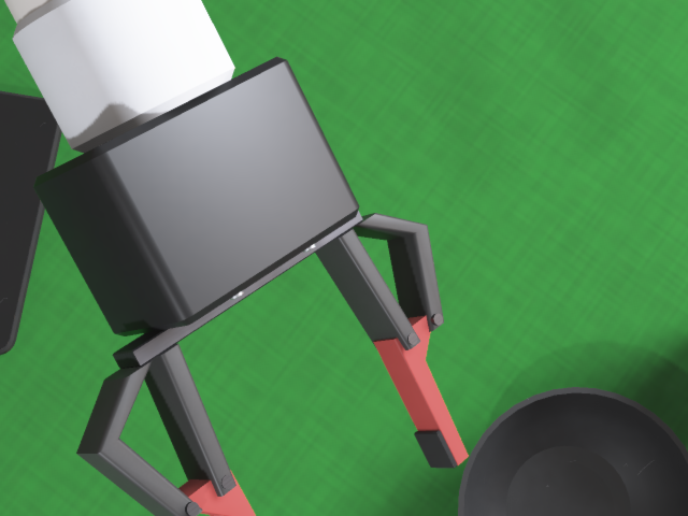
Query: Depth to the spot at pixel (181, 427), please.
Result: 15 inches
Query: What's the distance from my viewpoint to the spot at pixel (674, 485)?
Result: 24 inches
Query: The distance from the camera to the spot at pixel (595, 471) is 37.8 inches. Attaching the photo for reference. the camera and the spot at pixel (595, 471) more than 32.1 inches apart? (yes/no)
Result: yes
